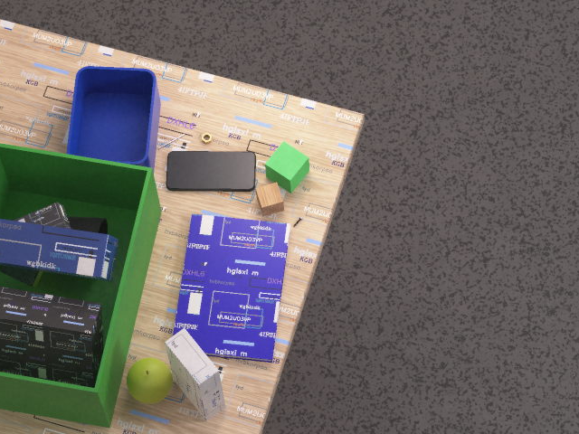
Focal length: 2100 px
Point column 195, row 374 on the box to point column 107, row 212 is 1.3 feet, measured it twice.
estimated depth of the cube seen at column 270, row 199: 10.6 feet
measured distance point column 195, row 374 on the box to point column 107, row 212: 1.3 feet
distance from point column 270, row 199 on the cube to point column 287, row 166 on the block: 0.2 feet
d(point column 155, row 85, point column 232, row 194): 0.7 feet
